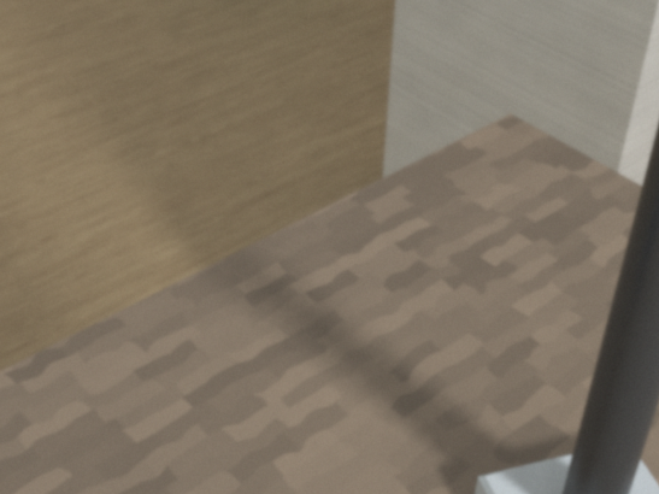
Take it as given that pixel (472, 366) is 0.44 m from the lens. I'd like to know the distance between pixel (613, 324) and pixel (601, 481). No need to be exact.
0.06 m
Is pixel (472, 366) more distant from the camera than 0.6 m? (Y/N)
N
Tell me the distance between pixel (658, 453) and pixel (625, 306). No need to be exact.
I get 0.13 m.
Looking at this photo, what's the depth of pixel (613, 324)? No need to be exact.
Depth: 0.31 m.
